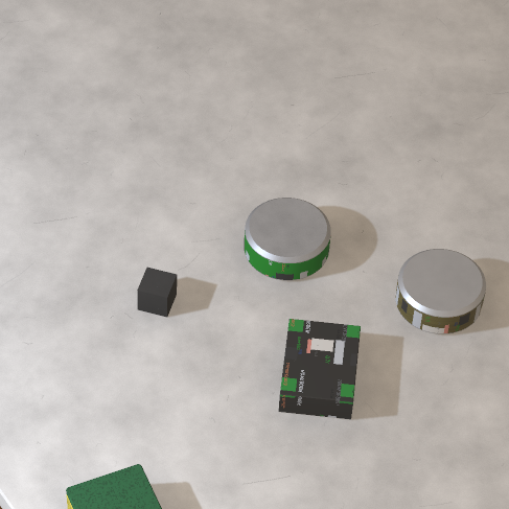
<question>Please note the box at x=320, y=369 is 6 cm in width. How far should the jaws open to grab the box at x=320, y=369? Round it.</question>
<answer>6 cm</answer>
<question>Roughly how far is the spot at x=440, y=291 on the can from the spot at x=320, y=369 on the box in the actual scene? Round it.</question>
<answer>13 cm</answer>
